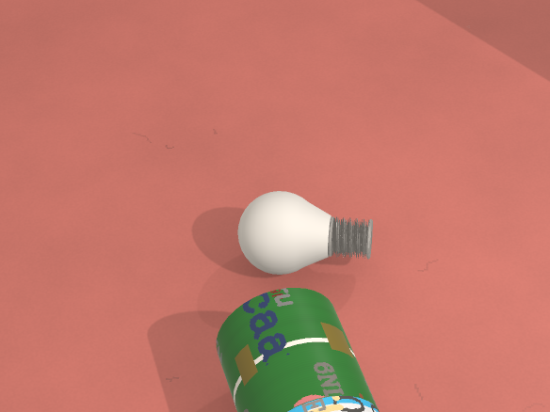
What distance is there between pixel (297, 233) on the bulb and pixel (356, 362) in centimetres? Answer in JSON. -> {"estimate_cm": 5.3}
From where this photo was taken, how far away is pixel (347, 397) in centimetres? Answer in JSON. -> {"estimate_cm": 30.7}
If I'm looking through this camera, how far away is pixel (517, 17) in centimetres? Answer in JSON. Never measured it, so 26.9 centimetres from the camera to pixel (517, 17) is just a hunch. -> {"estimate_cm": 46.7}
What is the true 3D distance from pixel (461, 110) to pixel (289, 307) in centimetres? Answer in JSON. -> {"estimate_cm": 13.3}
